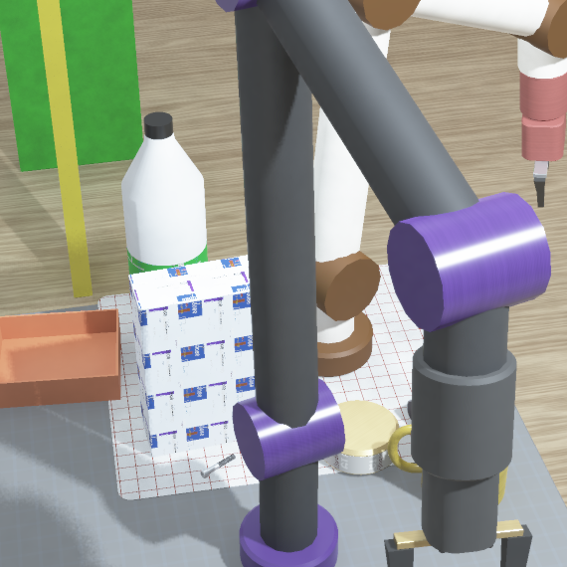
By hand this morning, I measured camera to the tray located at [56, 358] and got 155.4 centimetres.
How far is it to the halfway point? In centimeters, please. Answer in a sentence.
It works out to 77.7 centimetres.
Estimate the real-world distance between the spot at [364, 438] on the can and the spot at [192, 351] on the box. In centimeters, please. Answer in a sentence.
I get 20.4 centimetres.
